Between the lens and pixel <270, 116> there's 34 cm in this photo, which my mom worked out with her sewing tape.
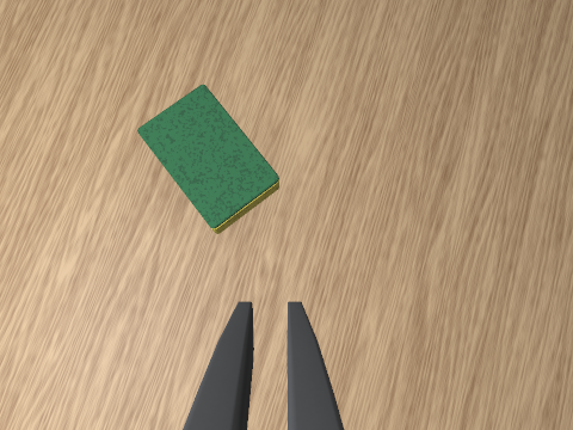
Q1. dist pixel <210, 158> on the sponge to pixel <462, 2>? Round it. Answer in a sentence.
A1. I get 23 cm.

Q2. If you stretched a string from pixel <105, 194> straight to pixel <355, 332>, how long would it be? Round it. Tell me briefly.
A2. 19 cm

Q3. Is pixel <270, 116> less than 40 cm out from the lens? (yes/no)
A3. Yes.

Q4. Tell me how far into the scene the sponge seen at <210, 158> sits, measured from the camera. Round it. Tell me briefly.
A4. 31 cm from the camera.

